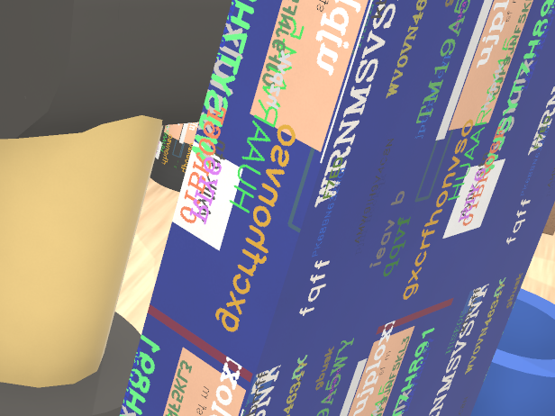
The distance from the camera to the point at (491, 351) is 64 centimeters.
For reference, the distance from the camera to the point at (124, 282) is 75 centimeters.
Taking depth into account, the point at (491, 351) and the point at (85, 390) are 20 centimeters apart.
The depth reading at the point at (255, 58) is 44 centimeters.
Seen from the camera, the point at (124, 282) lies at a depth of 75 centimeters.
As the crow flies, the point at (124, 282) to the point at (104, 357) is 15 centimeters.
